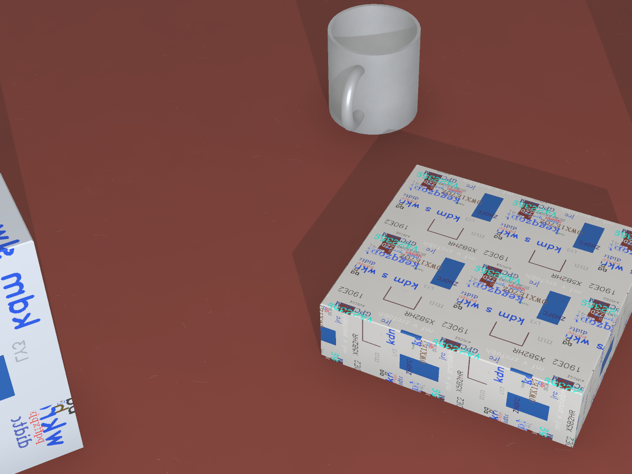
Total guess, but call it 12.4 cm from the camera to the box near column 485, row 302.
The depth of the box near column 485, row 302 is 85.8 cm.
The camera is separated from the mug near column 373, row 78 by 104.8 cm.
